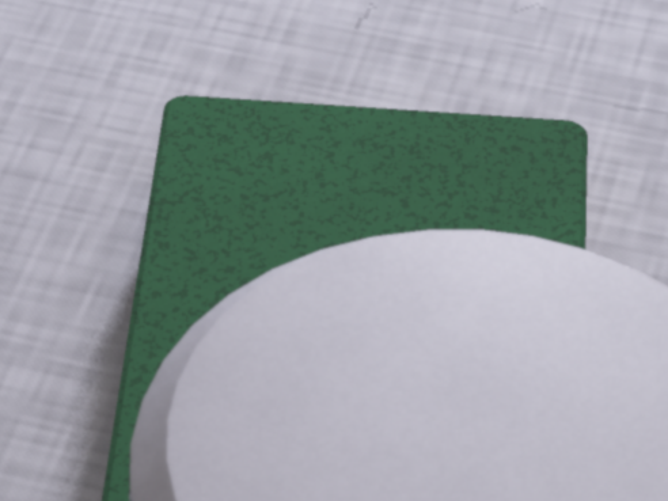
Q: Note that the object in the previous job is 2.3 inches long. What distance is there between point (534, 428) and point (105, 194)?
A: Around 7.7 inches.
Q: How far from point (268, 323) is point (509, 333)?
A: About 1.1 inches, straight-line.
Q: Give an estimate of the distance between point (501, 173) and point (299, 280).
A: That's roughly 5.7 inches.
